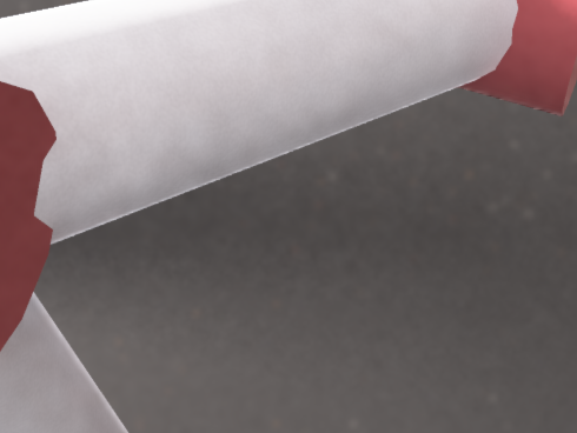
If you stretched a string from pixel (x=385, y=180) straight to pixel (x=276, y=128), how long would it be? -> about 37.9 centimeters
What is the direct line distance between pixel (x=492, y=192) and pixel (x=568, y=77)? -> about 31.2 centimeters
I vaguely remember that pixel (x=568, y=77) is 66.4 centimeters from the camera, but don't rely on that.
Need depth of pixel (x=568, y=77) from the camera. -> about 27.6 centimeters
